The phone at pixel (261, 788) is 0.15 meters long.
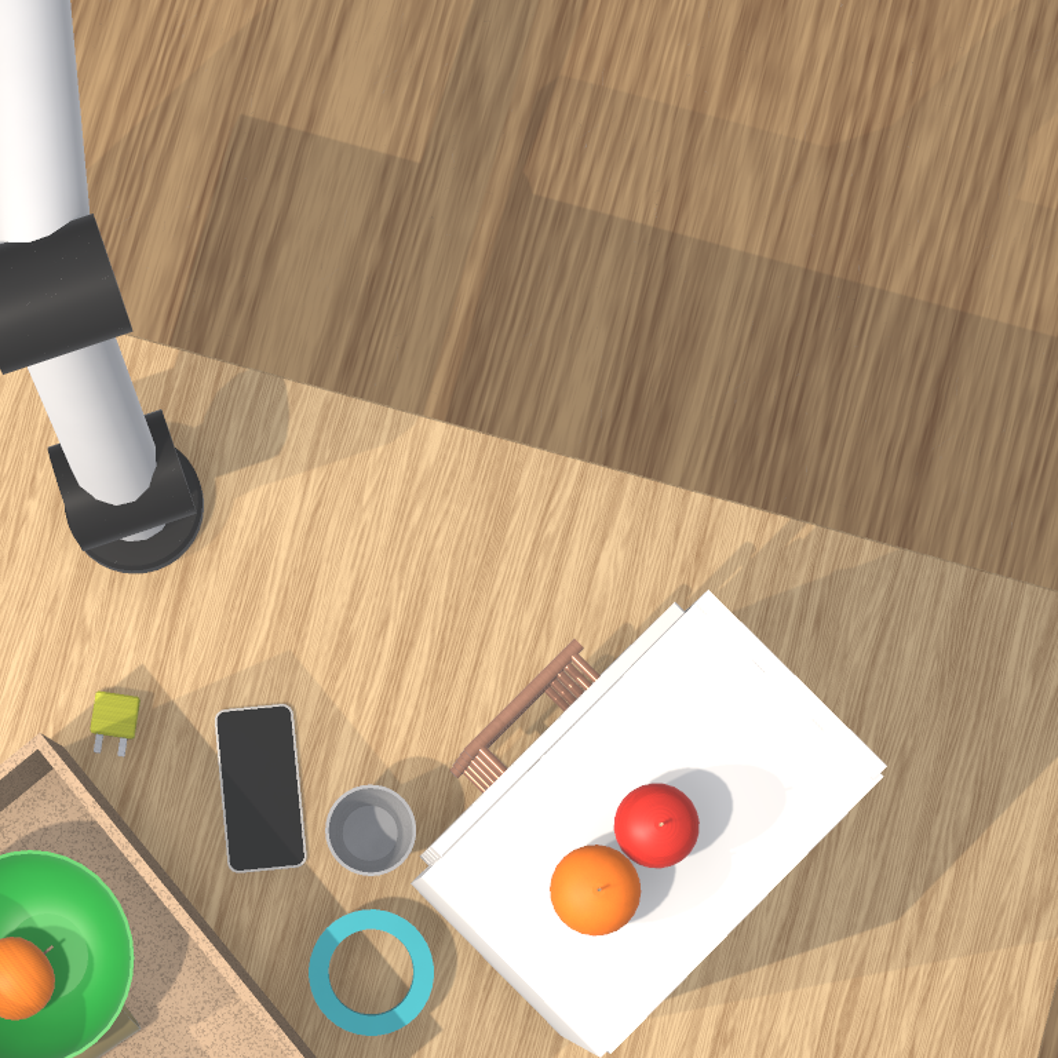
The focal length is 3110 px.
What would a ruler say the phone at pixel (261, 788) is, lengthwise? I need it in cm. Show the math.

Real span = 15.0 cm (as stated)
So the length is 15.0 cm.
